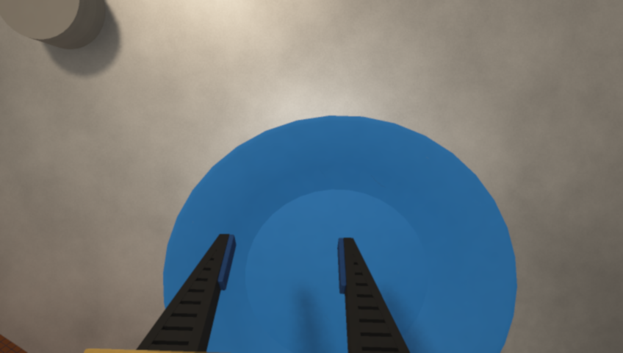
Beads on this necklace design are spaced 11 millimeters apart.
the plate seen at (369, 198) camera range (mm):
205
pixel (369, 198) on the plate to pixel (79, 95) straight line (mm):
191
